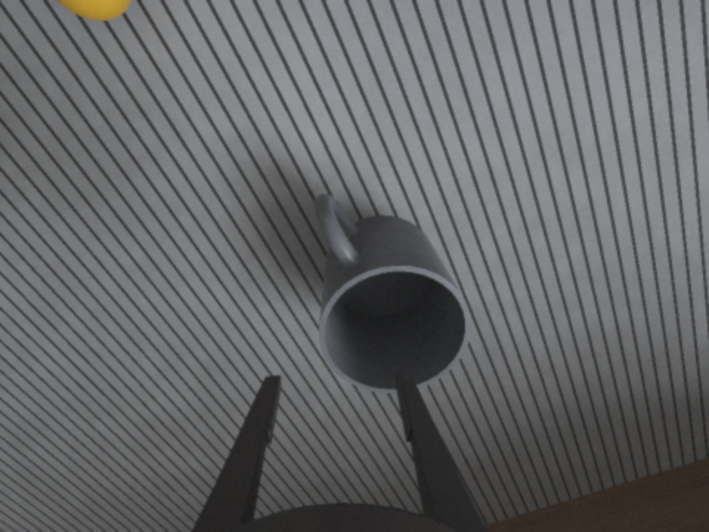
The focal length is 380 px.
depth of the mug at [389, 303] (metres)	0.288
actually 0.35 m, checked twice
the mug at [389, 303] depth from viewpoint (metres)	0.35
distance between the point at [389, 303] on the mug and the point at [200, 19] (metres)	0.261
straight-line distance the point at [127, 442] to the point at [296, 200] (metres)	0.34
